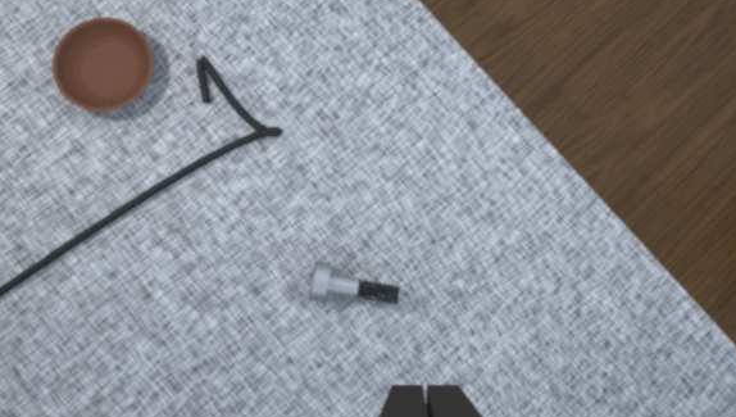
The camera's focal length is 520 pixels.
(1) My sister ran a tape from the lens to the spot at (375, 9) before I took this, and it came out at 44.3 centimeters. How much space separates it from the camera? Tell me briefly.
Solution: Using the given value, 44.3 centimeters.
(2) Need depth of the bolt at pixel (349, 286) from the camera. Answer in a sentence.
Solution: The depth is 40.1 centimeters.
